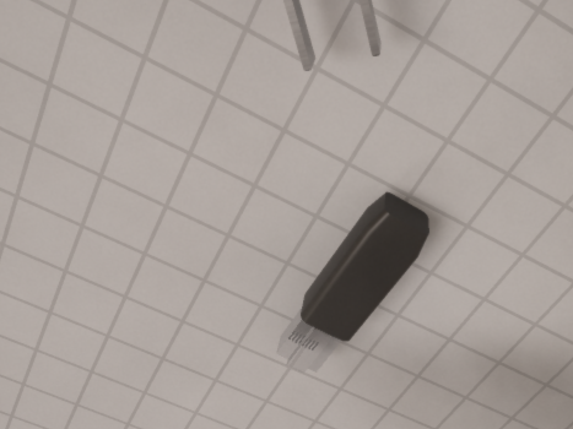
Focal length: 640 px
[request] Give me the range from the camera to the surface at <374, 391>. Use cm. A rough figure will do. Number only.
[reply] 18
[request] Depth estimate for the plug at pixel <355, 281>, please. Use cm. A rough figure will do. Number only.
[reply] 14
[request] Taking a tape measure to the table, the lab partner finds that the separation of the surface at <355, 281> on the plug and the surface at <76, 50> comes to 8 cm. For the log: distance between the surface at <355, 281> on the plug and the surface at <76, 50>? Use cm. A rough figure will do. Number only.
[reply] 8
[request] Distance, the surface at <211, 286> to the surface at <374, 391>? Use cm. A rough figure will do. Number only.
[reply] 6
